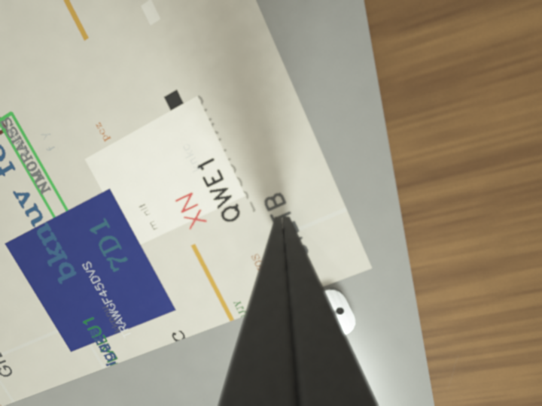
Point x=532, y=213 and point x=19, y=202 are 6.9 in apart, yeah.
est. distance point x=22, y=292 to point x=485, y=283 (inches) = 6.7
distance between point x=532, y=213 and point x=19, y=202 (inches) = 6.9
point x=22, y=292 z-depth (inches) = 3.5
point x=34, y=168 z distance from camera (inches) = 3.1
